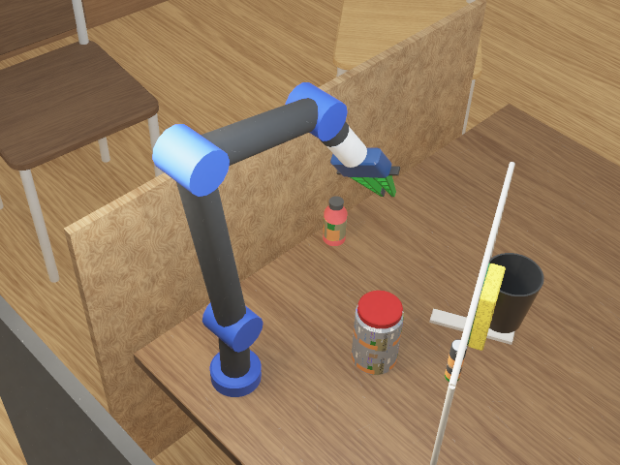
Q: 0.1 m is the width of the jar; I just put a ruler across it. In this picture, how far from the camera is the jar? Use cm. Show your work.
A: True span ≈ 10.0 cm, as given
Edge pixels: (354, 329), (401, 336)
Apparent span = sqrt((401 - 354)^2 + (336 - 329)^2) = 48 px
Focal length ≈ 880 px
Depth = focal length * true span / apparent span = 880 * 10.0 / 48 = 183.3 cm
